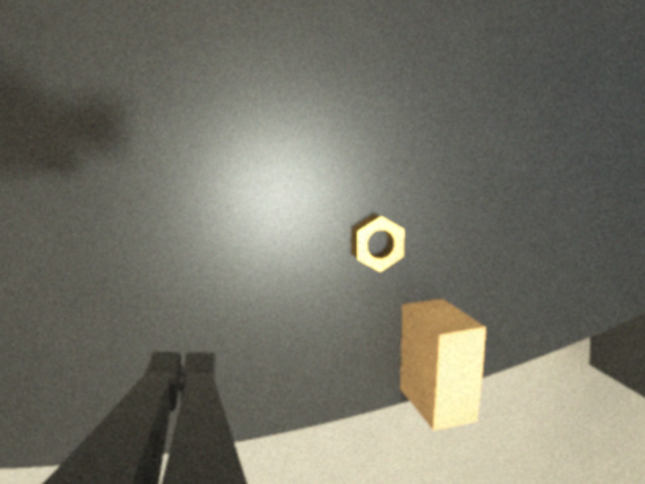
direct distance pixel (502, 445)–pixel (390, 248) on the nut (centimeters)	136.6
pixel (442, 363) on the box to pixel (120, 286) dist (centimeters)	26.1
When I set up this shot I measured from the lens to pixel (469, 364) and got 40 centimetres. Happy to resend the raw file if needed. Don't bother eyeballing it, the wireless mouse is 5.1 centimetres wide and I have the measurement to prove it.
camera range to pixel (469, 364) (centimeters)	40
